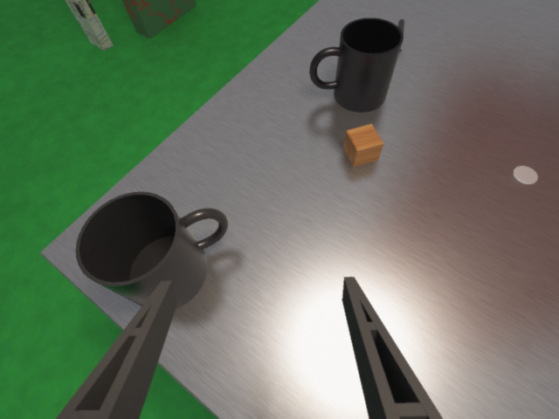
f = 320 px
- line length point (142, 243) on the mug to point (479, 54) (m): 0.54
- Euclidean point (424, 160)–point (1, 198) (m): 1.488
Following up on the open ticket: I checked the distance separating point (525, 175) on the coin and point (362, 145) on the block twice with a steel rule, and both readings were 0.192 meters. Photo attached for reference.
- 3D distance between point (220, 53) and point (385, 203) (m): 1.488
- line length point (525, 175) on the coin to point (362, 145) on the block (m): 0.192
